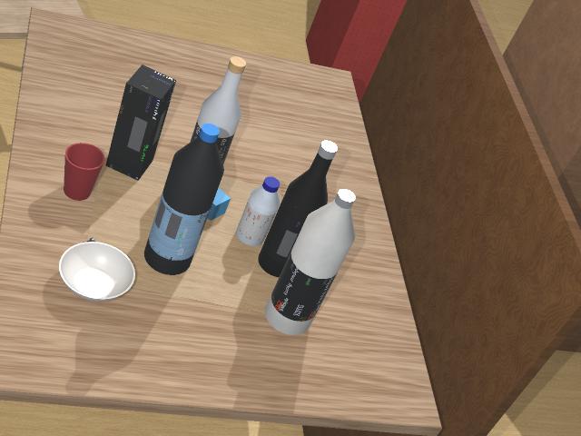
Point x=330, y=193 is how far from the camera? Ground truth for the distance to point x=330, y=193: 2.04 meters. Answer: The depth is 2.04 meters.
